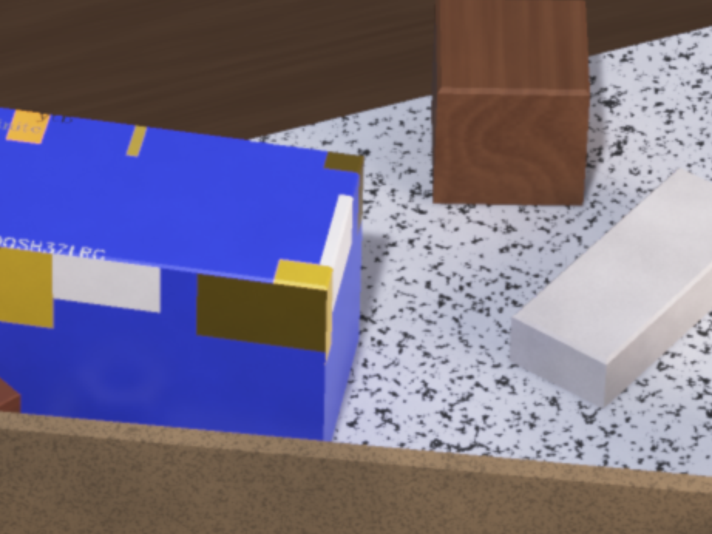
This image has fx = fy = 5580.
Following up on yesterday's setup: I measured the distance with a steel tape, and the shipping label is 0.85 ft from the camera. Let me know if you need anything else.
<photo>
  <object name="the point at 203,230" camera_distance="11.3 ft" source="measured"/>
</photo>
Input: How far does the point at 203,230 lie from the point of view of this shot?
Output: 11.3 ft
